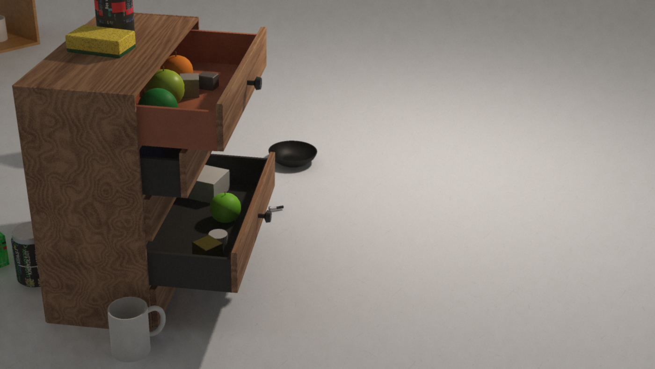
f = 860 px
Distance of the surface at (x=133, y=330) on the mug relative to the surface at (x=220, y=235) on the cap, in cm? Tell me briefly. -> They're about 30 cm apart.
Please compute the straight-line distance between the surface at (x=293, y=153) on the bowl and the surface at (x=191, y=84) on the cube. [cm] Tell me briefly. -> ~77 cm
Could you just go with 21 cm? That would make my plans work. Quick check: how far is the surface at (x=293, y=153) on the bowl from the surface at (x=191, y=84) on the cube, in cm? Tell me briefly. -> Roughly 77 cm in a straight line.
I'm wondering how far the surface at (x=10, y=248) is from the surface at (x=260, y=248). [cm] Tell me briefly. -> I get 58 cm.
